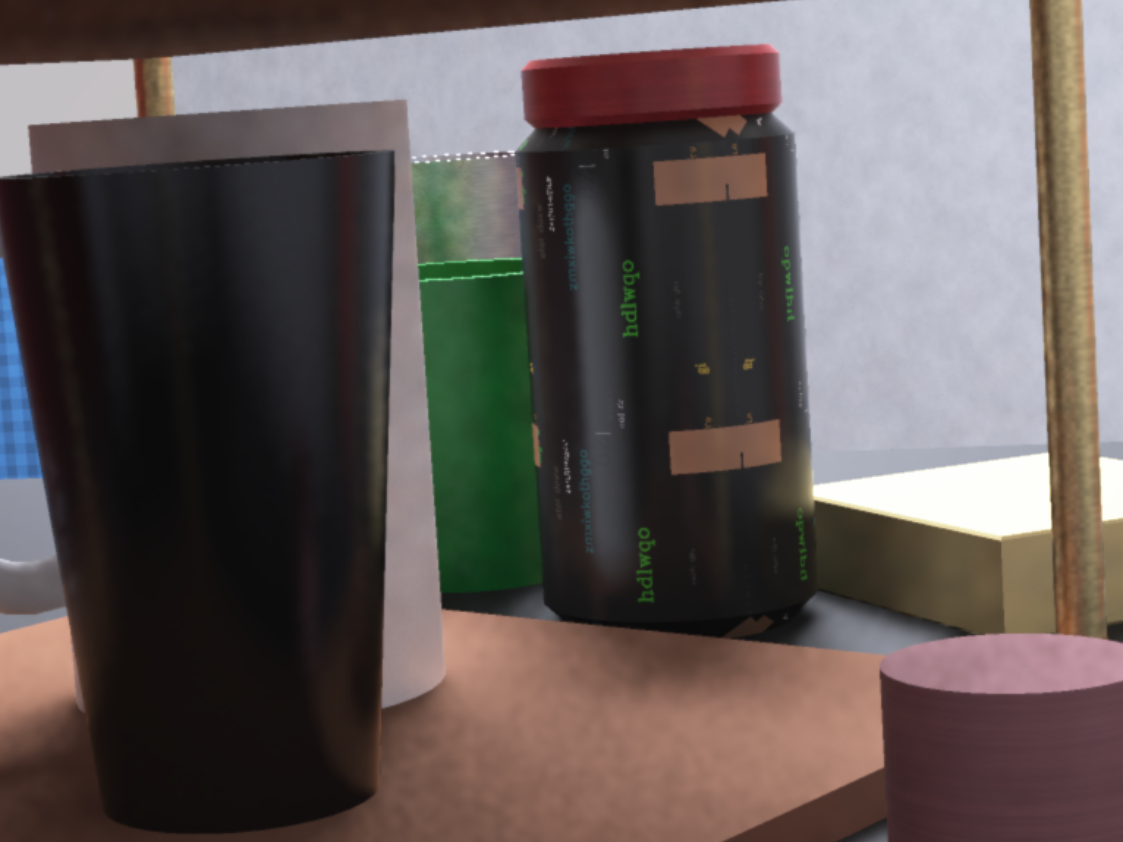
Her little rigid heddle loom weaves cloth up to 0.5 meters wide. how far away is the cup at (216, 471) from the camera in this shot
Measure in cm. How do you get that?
True size ≈ 5.4 cm
Endpoints: (48, 507), (386, 485)
Size in pixels = √((386 − 48)² + (507 − 485)²) = 339 px
Focal length ≈ 2560 px
Depth = focal length × true size ÷ size in pixels = 2560 × 5.4 ÷ 339 = 40.8 cm
